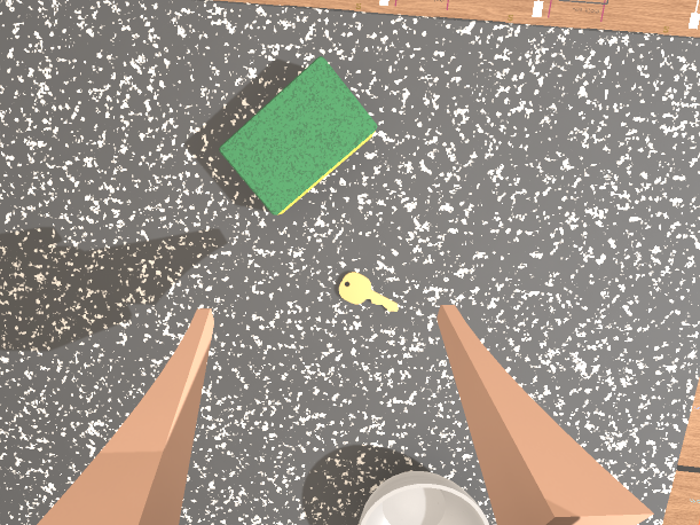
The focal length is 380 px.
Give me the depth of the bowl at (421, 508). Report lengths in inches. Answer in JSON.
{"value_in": 12}
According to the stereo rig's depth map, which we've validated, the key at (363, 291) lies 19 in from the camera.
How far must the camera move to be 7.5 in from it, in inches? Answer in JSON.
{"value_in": 11.5}
